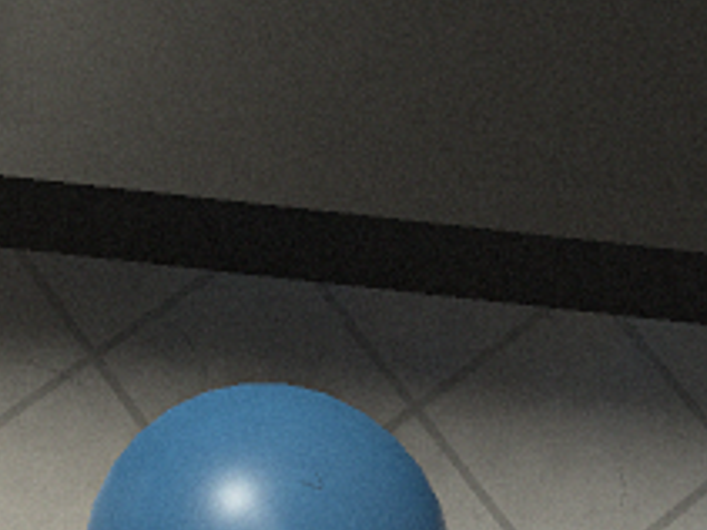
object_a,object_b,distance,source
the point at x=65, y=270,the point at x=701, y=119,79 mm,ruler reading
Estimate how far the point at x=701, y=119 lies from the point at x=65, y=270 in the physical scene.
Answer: 79 mm
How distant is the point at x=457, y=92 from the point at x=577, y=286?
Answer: 29 mm
